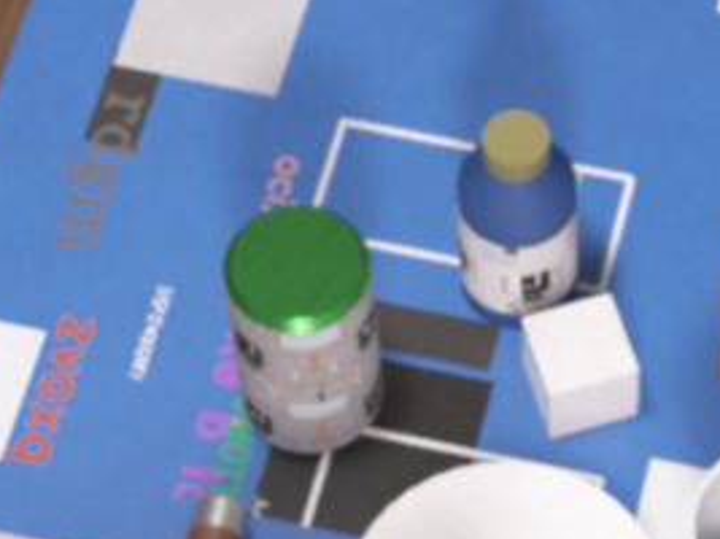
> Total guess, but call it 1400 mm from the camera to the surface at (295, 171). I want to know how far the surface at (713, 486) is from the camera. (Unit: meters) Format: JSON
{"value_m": 1.58}
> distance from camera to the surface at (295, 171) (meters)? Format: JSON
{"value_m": 1.8}
